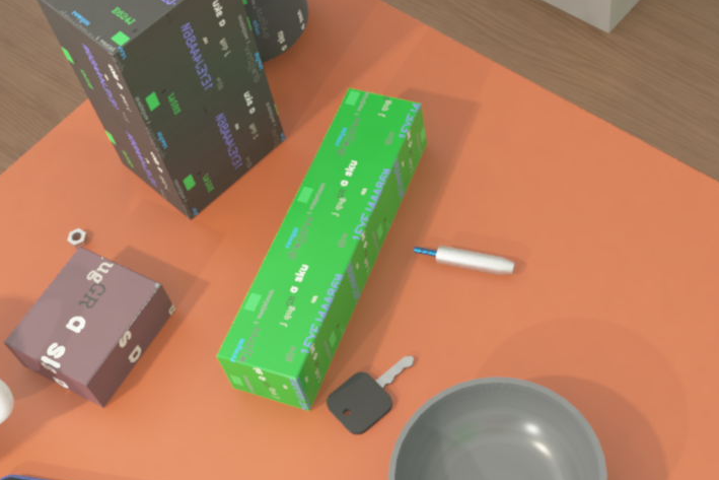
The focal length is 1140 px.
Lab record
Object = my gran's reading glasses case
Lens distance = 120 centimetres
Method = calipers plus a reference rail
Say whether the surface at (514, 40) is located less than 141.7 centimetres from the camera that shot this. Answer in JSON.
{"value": false}
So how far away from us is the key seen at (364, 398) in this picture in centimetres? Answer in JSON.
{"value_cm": 58.2}
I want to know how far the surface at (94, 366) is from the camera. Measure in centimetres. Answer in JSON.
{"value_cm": 58.5}
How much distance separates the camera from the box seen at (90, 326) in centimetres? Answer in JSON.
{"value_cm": 59.9}
